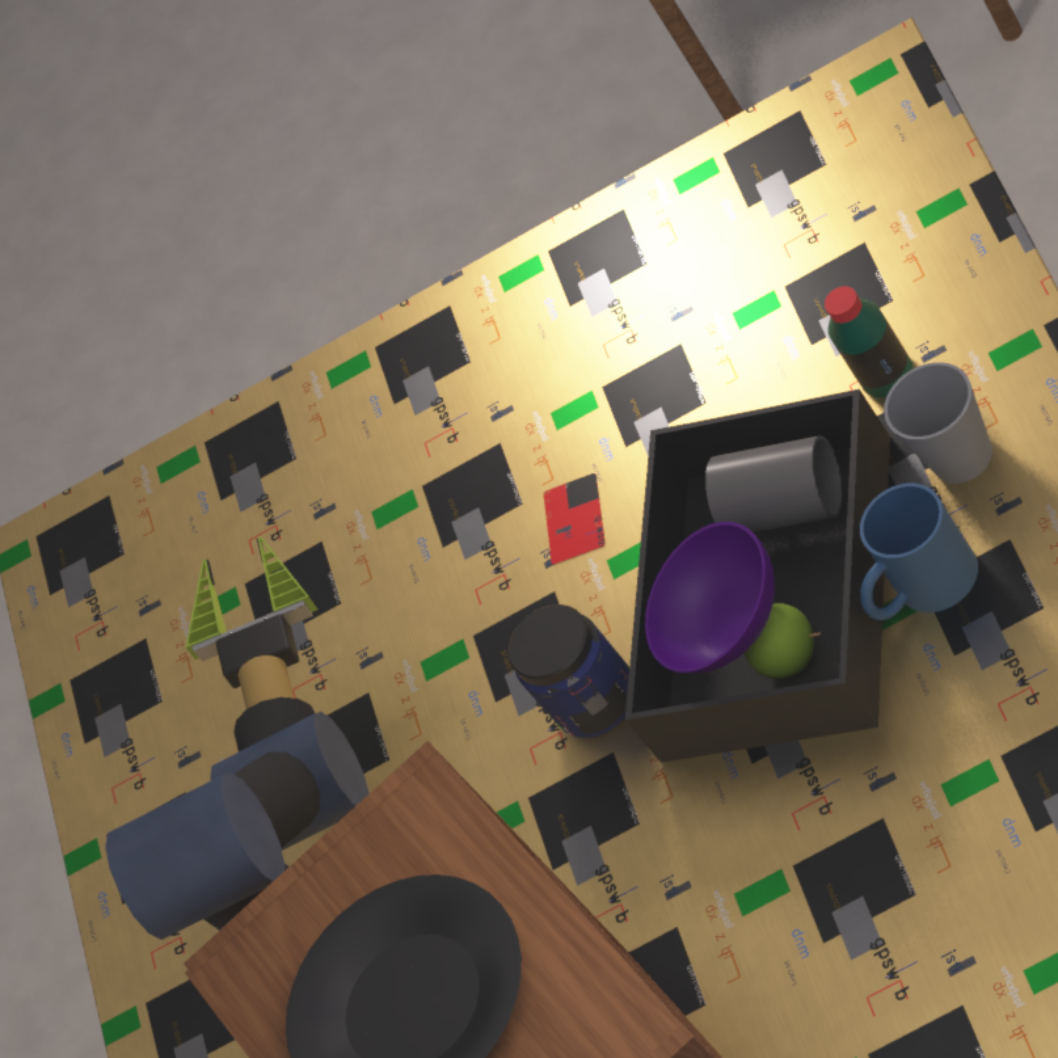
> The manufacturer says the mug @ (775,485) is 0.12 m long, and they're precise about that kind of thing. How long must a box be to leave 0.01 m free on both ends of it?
0.14 m
